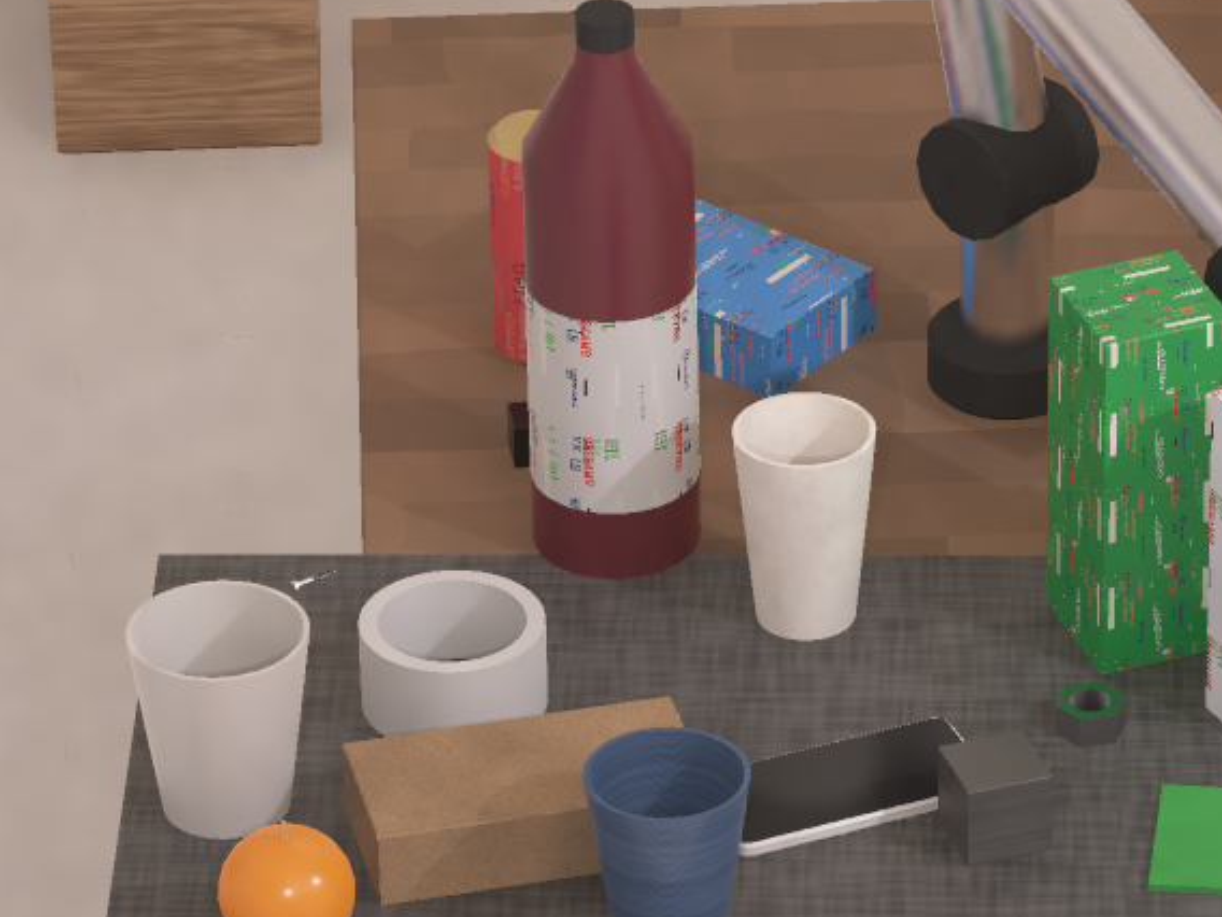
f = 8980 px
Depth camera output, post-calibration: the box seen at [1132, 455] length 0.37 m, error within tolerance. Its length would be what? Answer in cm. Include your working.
Physical size ≈ 37.0 cm (as stated)
Answer: 37.0 cm
